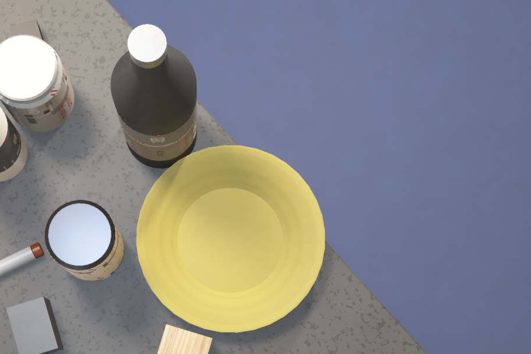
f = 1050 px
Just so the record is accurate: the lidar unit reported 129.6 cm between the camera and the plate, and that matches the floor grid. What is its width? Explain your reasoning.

Depth = 129.6 cm (given)
Edges: (136, 238), (324, 238)
Size in pixels = 324 - 136 = 188 px
Physical size = depth · size in pixels / focal length = 129.6 · 188 / 1050 = 23.2 cm
